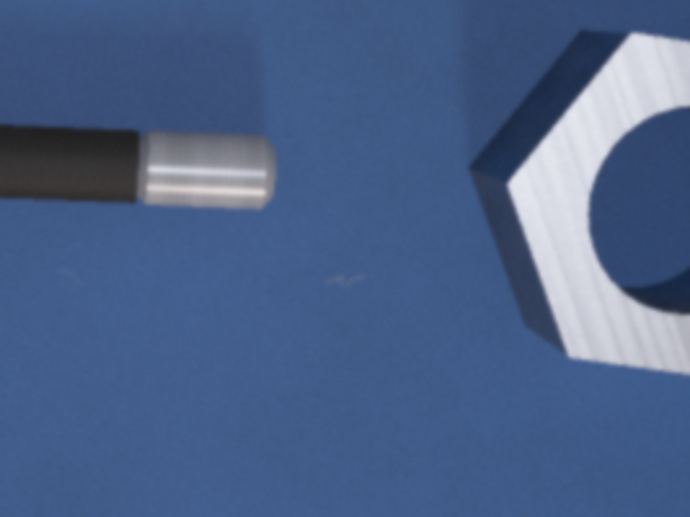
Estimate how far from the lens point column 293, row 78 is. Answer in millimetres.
192 mm
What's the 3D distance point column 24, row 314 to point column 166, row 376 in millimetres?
17 mm
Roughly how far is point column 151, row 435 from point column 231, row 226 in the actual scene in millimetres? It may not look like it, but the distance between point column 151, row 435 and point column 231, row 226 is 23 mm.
23 mm
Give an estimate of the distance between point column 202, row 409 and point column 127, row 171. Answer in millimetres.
27 mm
